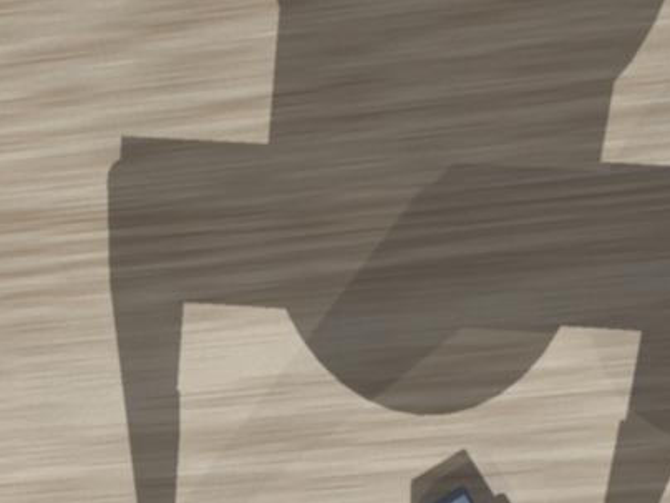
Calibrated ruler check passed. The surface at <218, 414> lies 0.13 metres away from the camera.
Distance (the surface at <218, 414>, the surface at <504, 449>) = 0.05 metres
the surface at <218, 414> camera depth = 0.13 metres
